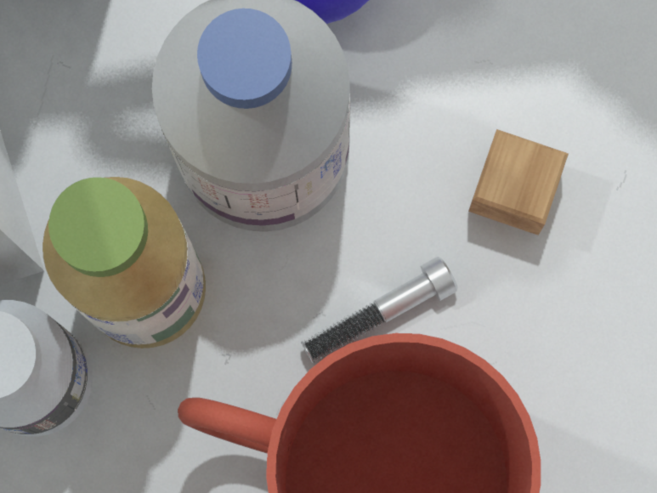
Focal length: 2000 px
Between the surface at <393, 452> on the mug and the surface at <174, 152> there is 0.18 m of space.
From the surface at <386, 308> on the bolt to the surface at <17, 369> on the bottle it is 0.183 m.
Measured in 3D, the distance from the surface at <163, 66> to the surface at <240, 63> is 0.059 m.
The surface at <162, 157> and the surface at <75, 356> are 0.118 m apart.
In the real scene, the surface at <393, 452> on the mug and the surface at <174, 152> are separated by 0.18 m, point to point.
